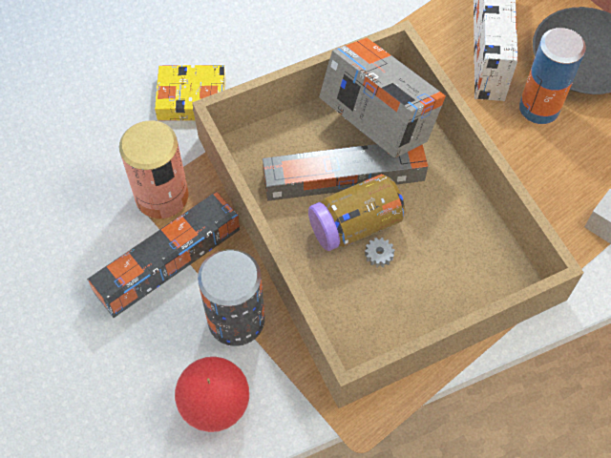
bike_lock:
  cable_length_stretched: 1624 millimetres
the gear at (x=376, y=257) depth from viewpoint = 1096 millimetres
